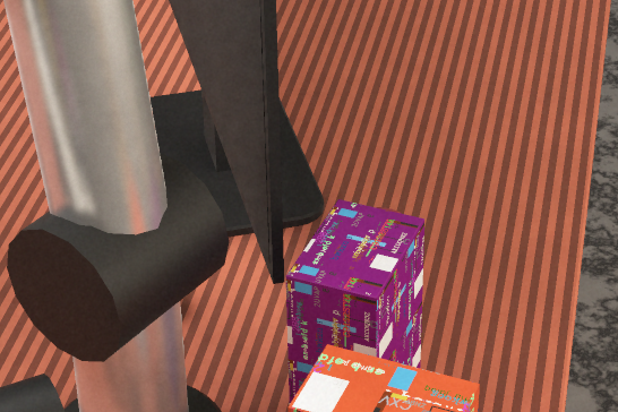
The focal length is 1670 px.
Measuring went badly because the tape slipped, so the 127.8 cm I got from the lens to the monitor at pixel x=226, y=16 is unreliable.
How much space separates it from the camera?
Estimated at 117.8 cm.
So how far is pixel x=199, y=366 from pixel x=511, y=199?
Estimated: 32.5 cm.
